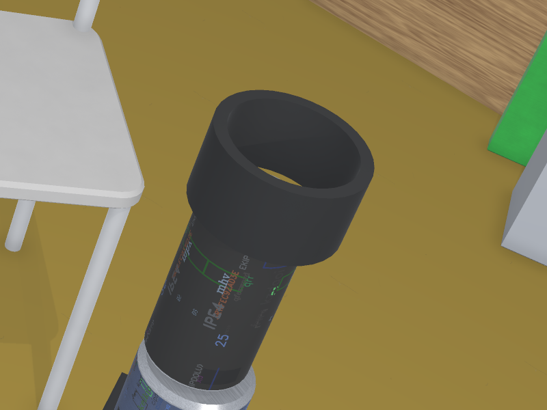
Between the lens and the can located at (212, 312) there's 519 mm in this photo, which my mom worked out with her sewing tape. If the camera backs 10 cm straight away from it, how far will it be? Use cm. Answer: 61.9
